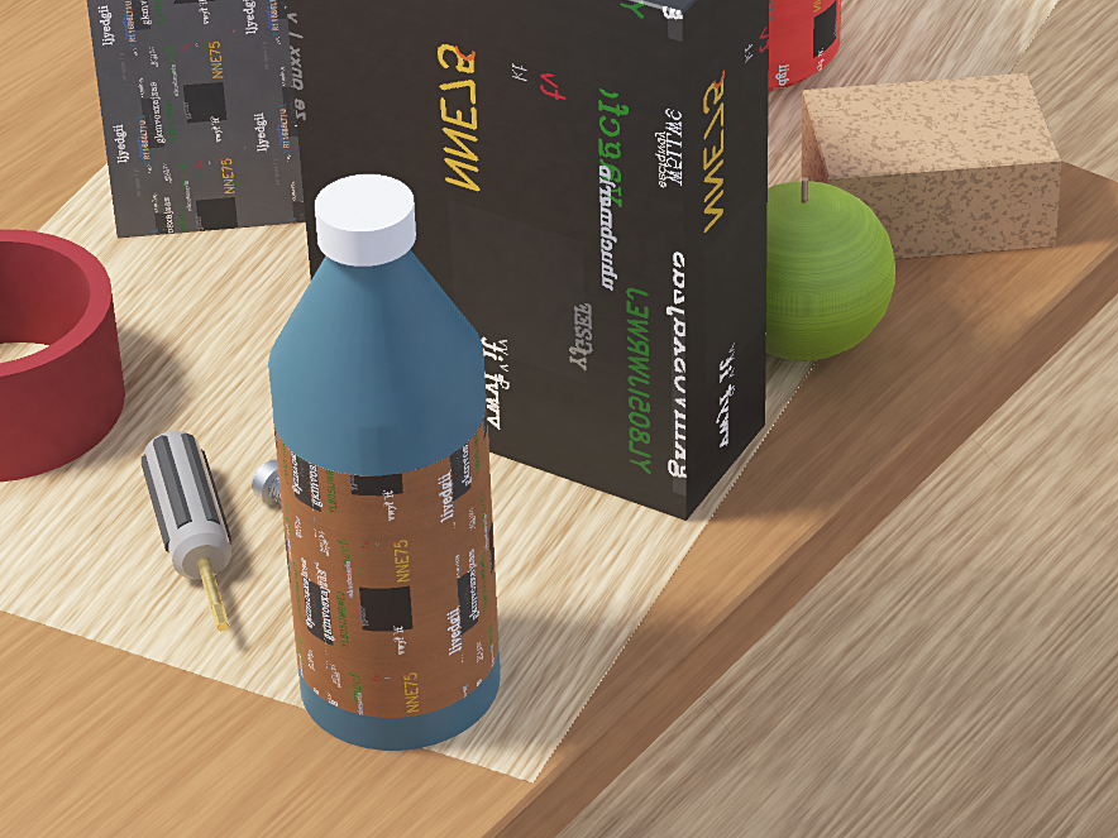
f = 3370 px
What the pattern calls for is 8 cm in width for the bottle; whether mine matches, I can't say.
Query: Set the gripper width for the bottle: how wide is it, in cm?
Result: 7
